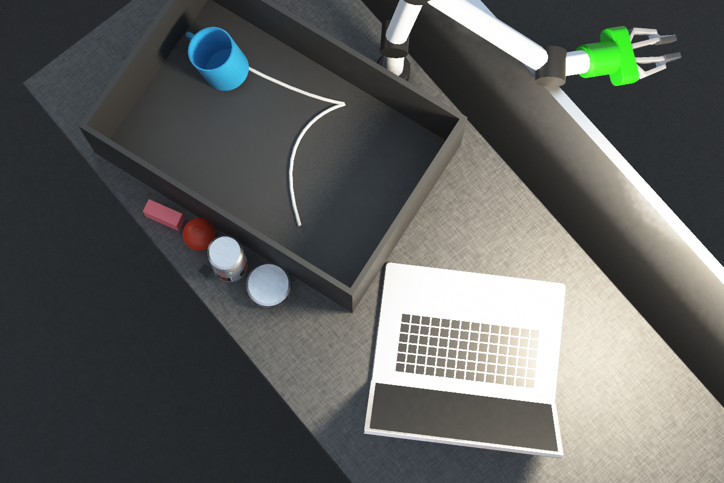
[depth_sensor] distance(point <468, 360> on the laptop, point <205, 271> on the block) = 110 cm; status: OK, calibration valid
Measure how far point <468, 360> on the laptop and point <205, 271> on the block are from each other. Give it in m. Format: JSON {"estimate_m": 1.1}
